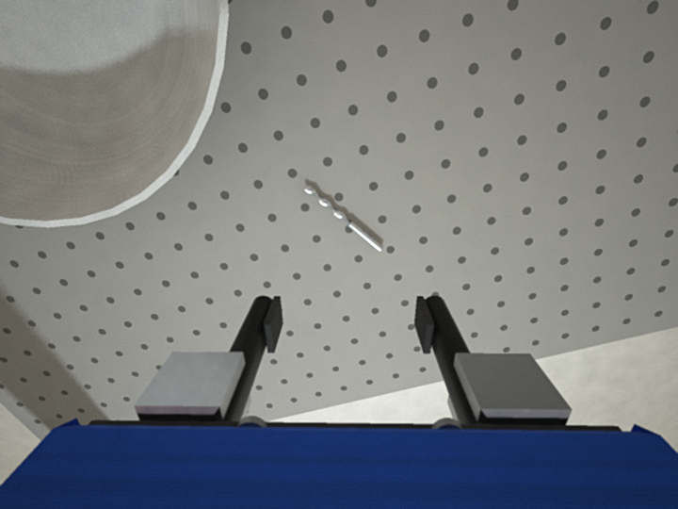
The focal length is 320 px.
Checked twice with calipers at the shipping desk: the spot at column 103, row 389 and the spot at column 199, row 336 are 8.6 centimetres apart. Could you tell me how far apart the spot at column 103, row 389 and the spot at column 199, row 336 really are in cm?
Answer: 8.6 centimetres
